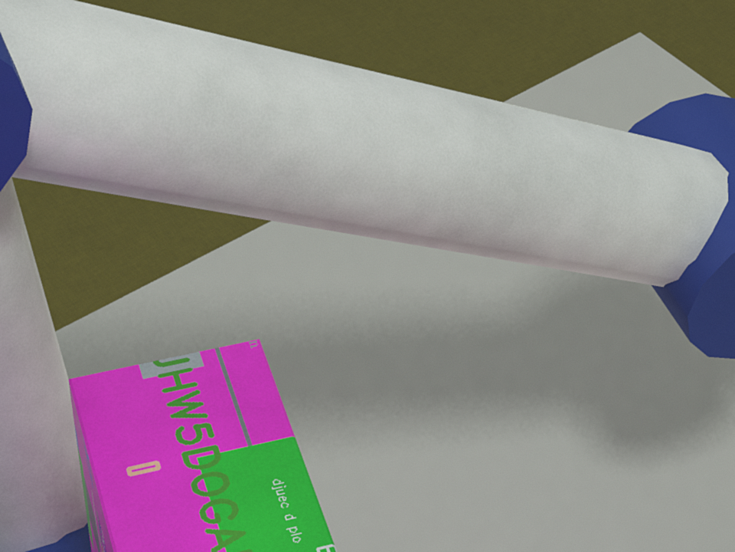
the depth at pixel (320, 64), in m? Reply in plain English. Pixel (320, 64) is at a depth of 0.61 m.
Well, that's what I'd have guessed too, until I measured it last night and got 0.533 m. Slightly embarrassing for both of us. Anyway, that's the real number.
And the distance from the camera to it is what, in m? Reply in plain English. Relative to the camera, pixel (320, 64) sits at a depth of 0.533 m.
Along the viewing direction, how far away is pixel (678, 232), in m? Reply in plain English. The distance from the camera to pixel (678, 232) is 0.611 m.
